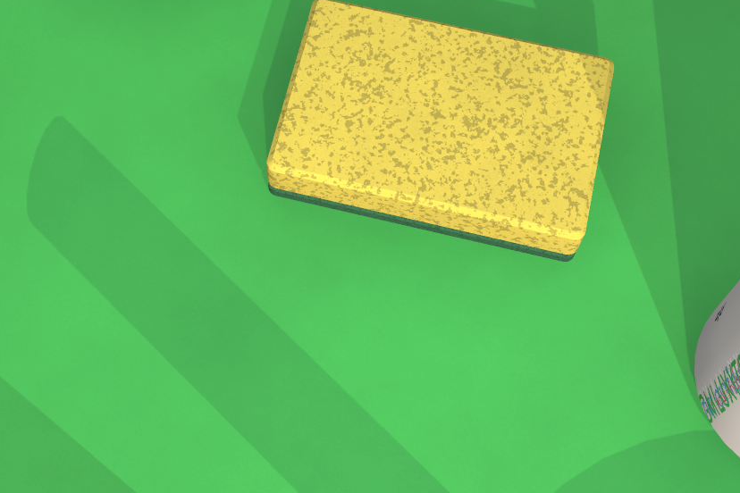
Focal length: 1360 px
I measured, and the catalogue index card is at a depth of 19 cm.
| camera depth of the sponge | 48 cm |
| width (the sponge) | 8 cm |
